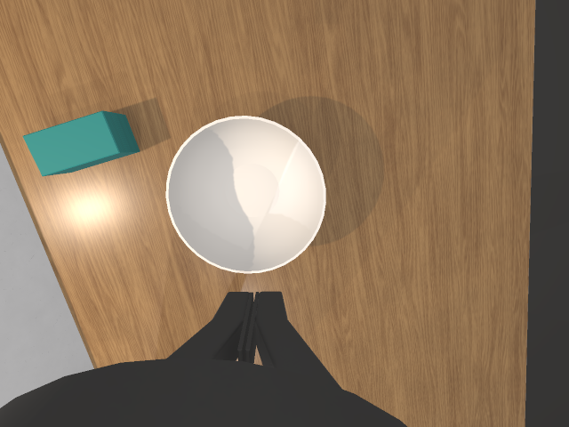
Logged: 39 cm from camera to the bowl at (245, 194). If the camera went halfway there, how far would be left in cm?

19.5

